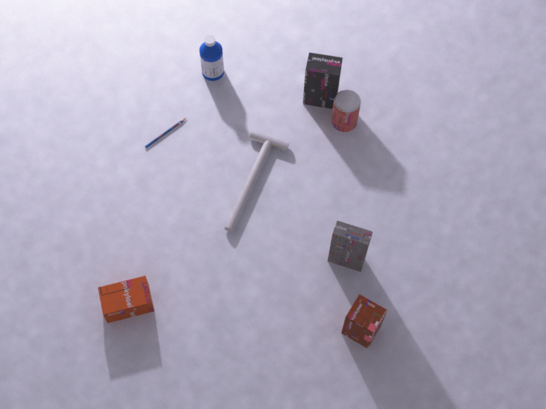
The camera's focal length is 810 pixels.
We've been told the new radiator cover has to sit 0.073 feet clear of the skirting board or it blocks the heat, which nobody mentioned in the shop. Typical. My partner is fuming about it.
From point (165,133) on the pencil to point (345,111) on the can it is 1.7 feet.
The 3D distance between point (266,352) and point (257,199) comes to 1.4 feet.
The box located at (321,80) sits 7.3 feet from the camera.
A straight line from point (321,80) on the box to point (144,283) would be 2.4 feet long.
